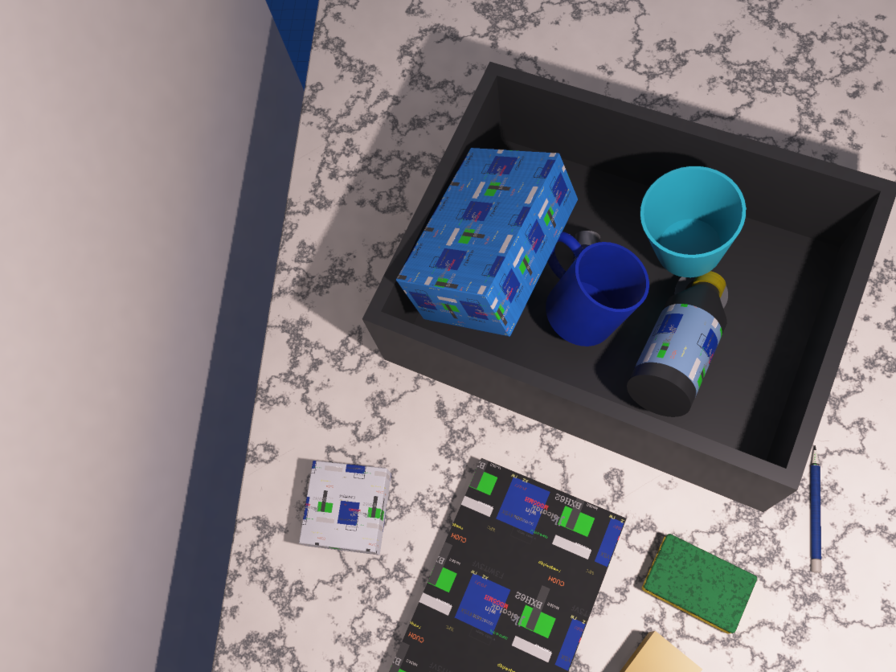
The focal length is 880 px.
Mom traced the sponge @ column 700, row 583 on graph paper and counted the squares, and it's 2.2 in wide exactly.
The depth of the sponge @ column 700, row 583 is 31 in.
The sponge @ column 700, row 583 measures 2.2 in across.
